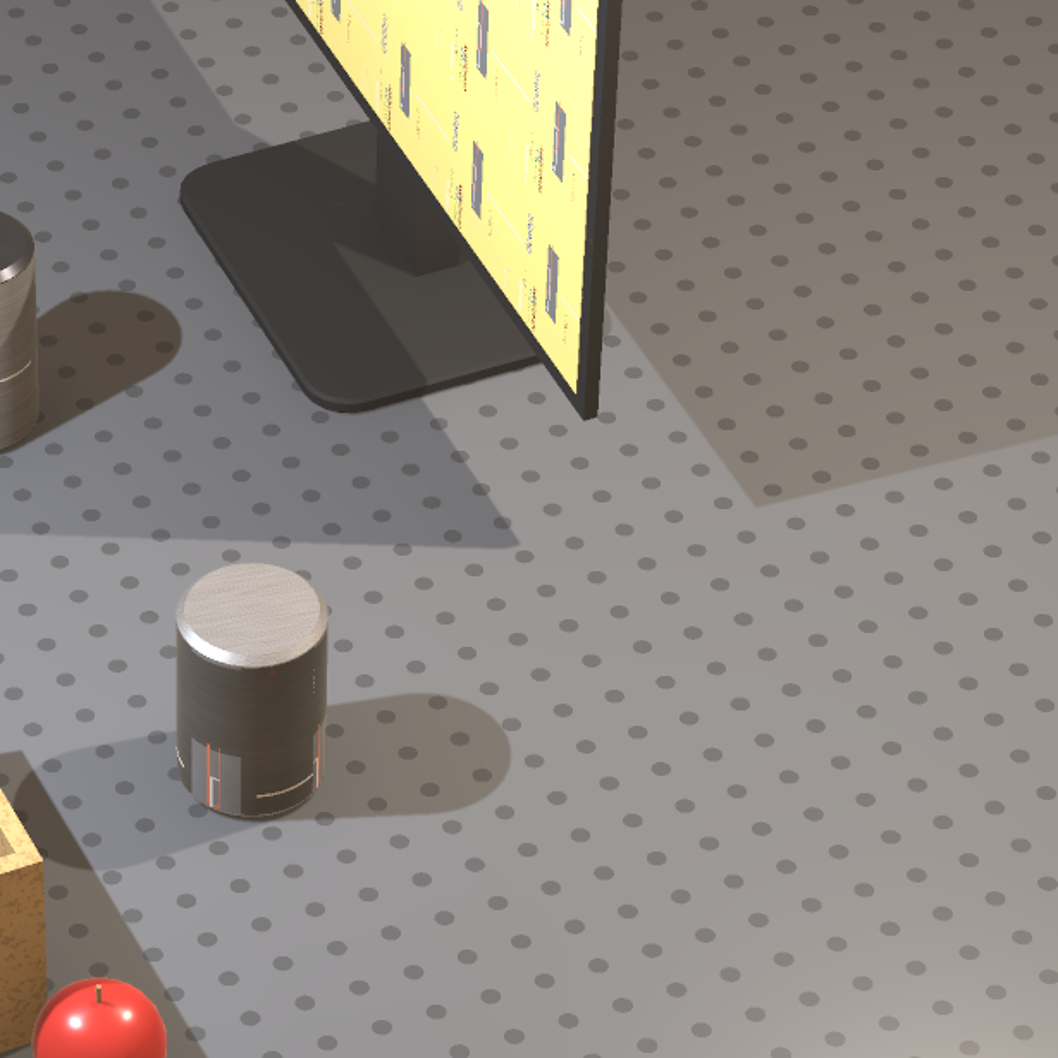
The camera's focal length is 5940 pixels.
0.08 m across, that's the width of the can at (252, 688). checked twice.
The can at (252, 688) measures 0.08 m across.
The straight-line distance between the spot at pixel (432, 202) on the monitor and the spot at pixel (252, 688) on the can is 0.43 m.
